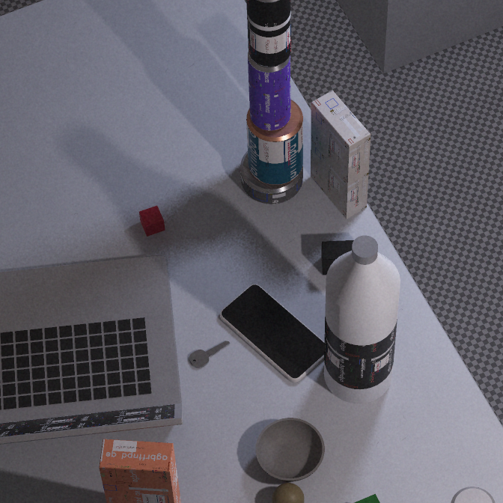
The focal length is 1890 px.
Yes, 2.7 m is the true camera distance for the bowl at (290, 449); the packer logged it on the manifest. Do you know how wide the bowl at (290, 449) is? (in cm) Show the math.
Depth ≈ 270.0 cm (from the question)
Edge pixels: (255, 449), (324, 449)
Size in pixels = 324 - 255 = 69 px
Real size = depth * size in pixels / focal length = 270.0 * 69 / 1890 = 9.9 cm
